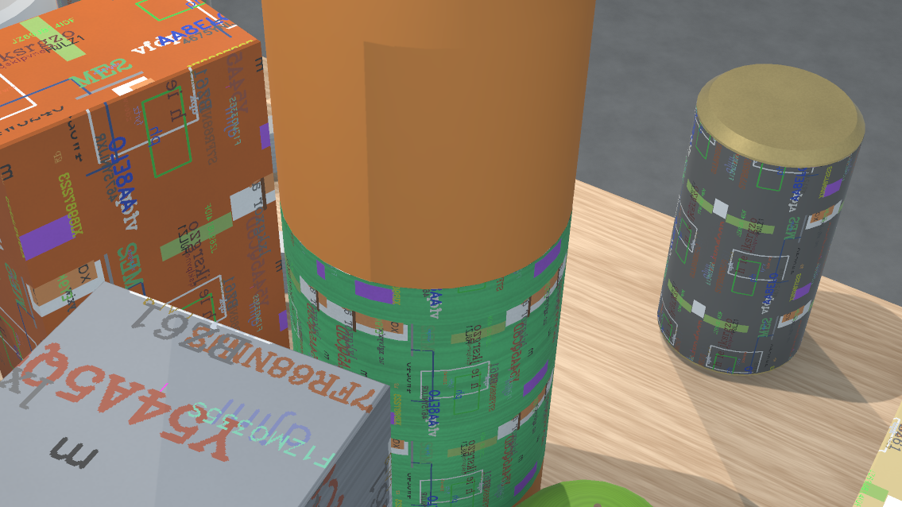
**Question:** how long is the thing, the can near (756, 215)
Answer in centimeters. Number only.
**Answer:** 13.2

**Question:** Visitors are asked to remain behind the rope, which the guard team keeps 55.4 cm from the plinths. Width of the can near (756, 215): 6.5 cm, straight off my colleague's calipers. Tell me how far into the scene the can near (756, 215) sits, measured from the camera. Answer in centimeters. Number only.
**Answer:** 49.6

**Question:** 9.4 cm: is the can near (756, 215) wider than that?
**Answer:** no

